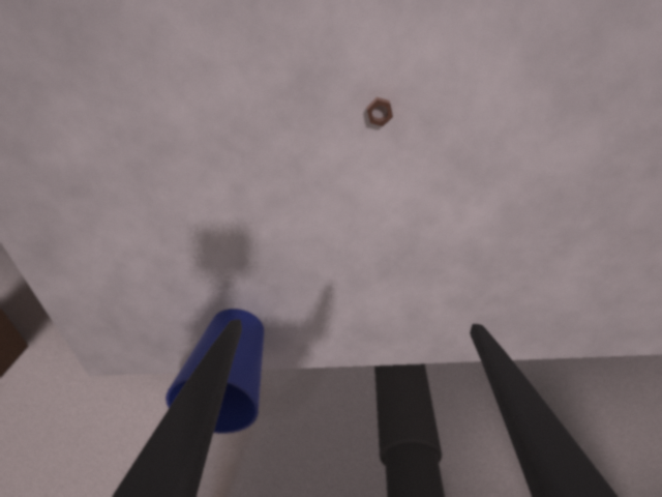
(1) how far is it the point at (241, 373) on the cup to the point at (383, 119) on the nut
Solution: 26.5 cm
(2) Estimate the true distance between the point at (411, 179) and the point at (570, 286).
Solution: 21.5 cm
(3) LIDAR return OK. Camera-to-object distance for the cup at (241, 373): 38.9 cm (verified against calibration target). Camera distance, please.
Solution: 38.9 cm
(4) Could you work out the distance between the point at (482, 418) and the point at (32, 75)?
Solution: 201.7 cm
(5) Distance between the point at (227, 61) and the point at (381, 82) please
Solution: 12.3 cm
